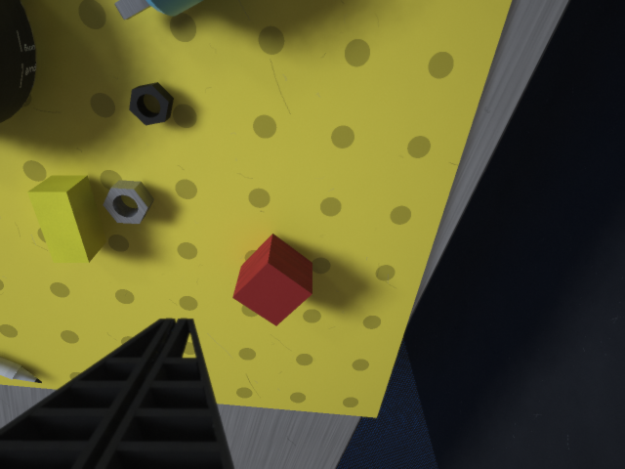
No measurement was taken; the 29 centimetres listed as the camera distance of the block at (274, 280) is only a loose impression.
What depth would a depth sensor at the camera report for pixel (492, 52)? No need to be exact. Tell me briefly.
The distance between the lens and pixel (492, 52) is 18 centimetres.

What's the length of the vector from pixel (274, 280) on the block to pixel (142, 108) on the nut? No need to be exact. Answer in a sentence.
A straight line from pixel (274, 280) on the block to pixel (142, 108) on the nut would be 10 centimetres long.

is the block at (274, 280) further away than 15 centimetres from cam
Yes.

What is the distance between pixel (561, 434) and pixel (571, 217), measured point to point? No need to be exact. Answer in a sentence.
A string stretched from pixel (561, 434) to pixel (571, 217) would measure 24 centimetres.

